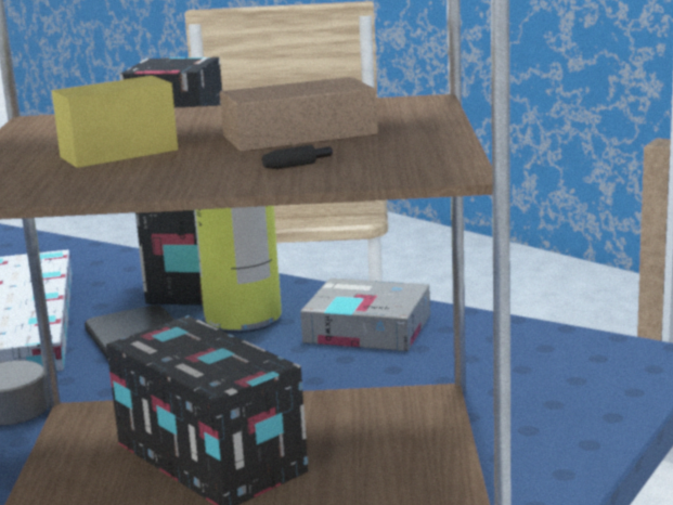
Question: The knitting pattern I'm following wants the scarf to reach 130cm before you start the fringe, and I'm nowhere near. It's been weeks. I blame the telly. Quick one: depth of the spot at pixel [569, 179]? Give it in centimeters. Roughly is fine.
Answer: around 339cm

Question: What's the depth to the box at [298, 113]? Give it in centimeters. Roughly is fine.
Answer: around 67cm

